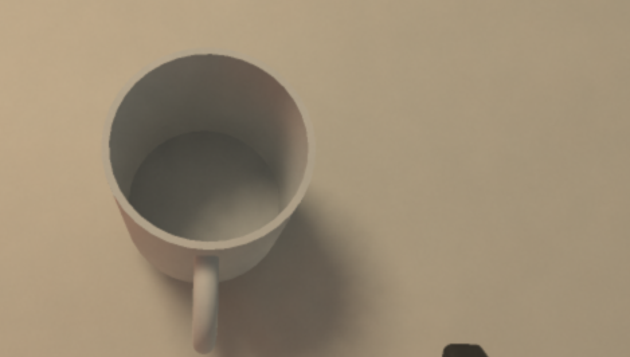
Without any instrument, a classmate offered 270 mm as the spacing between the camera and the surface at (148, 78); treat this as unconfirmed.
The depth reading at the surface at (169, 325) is 326 mm.
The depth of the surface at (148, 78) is 268 mm.
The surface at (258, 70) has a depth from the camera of 275 mm.
